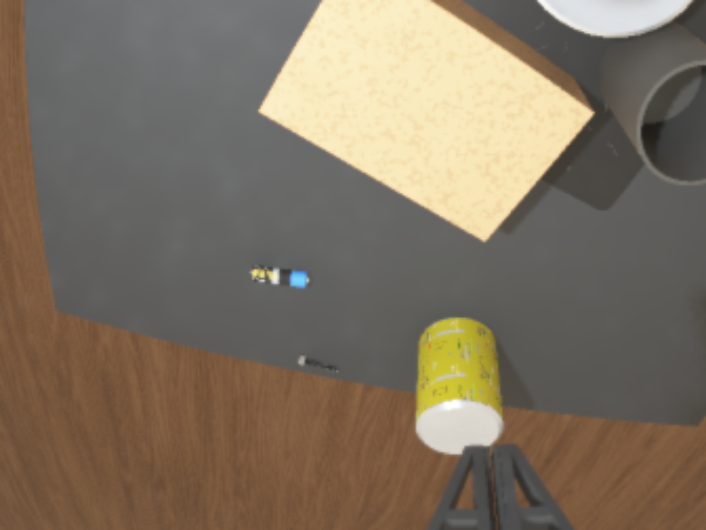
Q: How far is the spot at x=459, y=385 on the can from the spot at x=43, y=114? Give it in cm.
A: about 43.1 cm
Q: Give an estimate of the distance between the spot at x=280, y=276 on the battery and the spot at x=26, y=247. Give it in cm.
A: about 131.1 cm
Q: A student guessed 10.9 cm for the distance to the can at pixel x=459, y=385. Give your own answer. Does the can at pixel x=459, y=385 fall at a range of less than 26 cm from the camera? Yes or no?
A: no
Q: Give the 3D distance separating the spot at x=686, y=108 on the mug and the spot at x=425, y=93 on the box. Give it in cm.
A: about 21.6 cm
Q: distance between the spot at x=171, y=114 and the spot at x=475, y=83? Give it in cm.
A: about 25.3 cm
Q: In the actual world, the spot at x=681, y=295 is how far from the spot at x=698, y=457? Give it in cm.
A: about 165.1 cm
